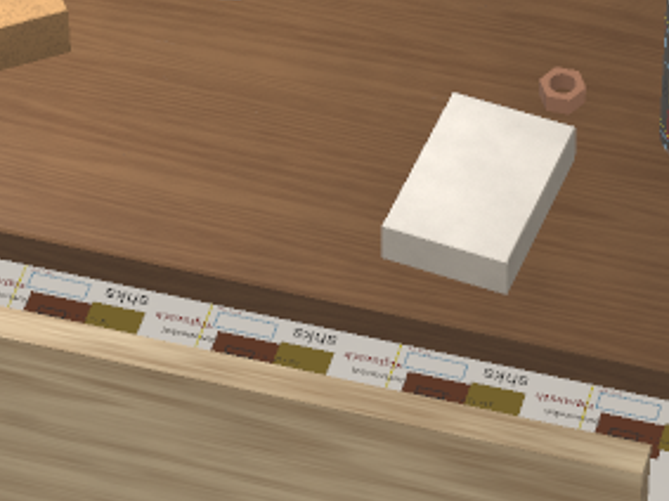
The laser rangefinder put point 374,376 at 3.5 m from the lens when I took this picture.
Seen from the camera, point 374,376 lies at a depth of 3.5 m.
